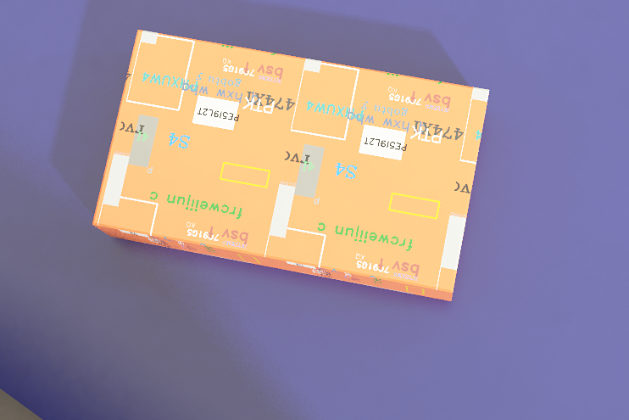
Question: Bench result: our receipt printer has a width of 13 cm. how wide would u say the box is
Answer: approximately 8.2 cm

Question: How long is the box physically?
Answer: approximately 14.1 cm

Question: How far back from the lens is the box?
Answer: approximately 51.5 cm

